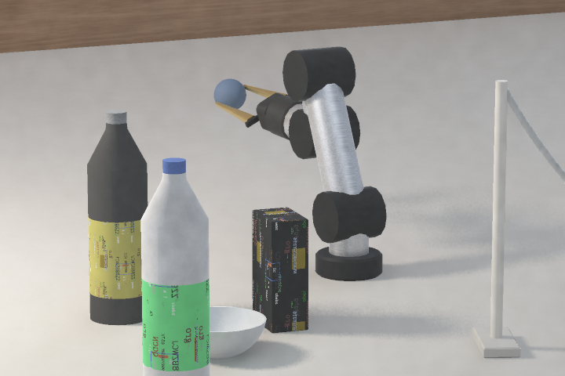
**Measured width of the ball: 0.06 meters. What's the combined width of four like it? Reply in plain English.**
That comes to 0.24 meters.

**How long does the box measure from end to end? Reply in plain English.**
It's 0.2 meters long.

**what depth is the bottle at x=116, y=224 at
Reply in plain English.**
3.4 meters.

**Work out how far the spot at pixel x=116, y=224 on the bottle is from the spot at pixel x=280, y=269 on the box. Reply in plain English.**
0.27 meters

